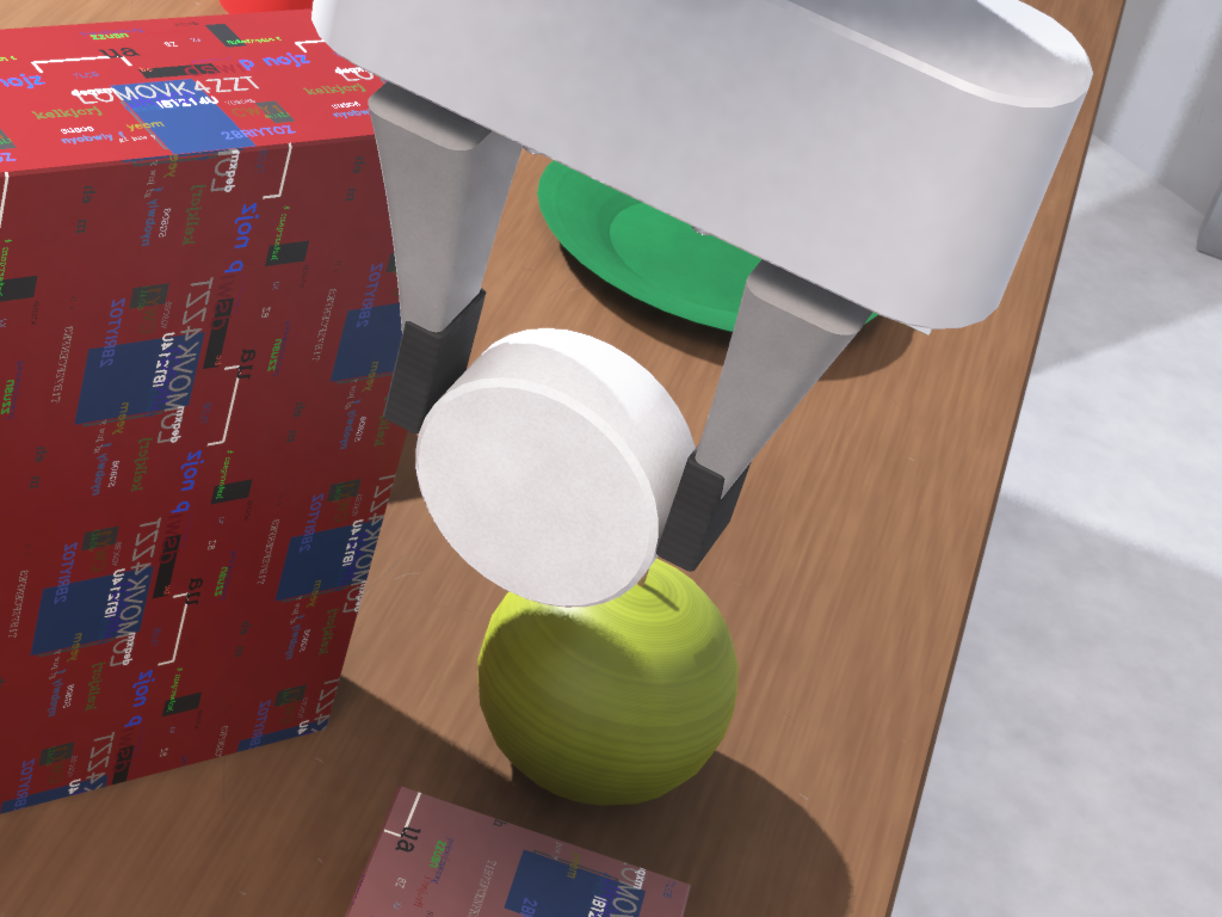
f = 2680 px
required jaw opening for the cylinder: 0.05 m.
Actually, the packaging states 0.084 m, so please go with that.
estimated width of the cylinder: 0.084 m.
